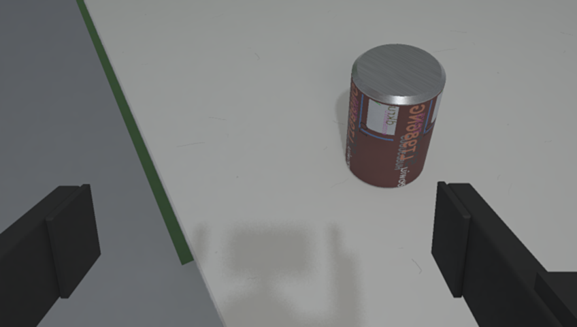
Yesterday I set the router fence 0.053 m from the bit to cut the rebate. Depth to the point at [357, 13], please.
Approx. 0.642 m

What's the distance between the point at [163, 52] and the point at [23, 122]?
Approx. 1.481 m

